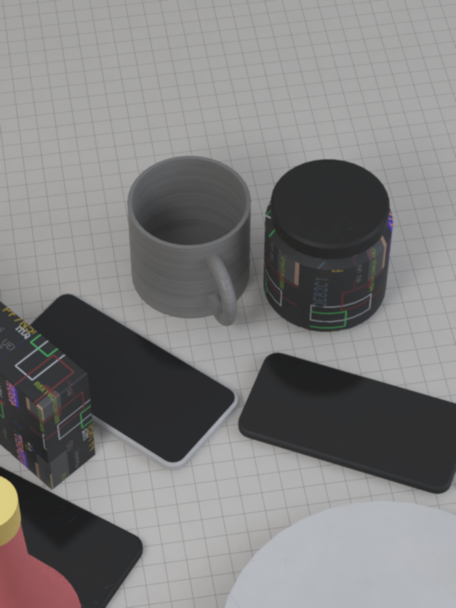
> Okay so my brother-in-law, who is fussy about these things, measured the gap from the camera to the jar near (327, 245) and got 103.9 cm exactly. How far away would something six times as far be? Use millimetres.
6234 mm
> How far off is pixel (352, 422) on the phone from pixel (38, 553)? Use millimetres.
approximately 194 mm
